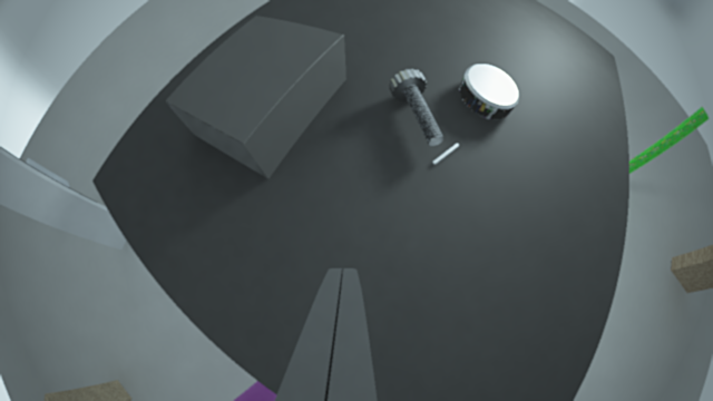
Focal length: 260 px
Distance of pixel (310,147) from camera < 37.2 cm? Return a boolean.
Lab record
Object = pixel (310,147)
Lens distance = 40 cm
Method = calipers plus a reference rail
False
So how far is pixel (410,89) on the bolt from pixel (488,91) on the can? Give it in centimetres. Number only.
14
